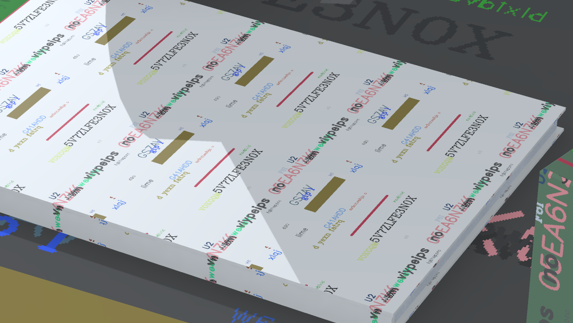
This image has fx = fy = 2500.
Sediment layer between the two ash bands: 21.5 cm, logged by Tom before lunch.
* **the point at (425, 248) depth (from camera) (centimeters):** 74.6
